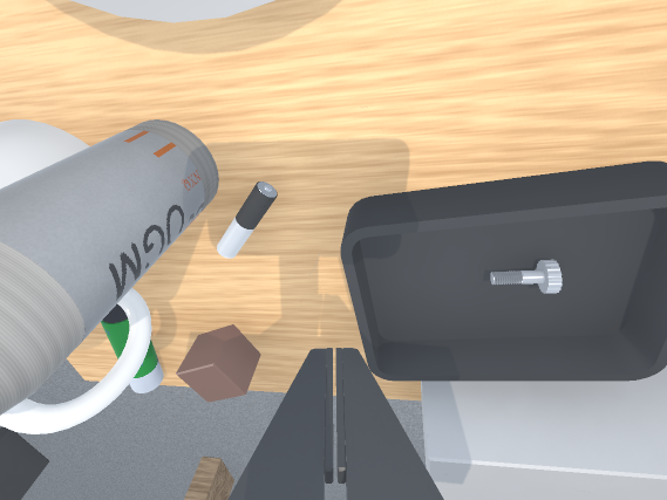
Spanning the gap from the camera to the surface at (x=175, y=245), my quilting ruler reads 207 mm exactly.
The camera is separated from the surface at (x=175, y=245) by 207 mm.
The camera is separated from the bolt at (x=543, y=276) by 166 mm.
